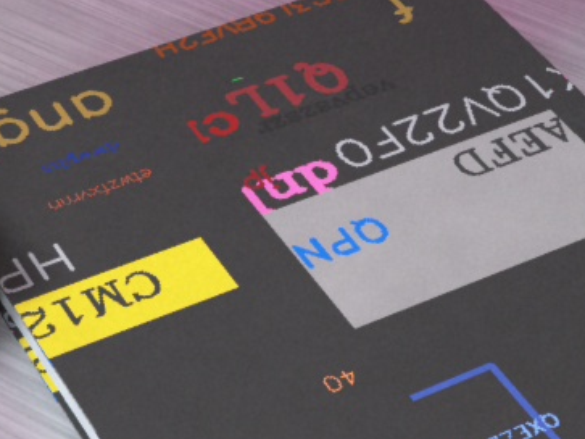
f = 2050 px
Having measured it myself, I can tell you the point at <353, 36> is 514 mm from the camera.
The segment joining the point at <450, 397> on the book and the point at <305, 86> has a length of 108 mm.
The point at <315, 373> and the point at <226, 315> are 26 mm apart.
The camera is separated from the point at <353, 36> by 514 mm.
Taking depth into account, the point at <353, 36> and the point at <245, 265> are 88 mm apart.
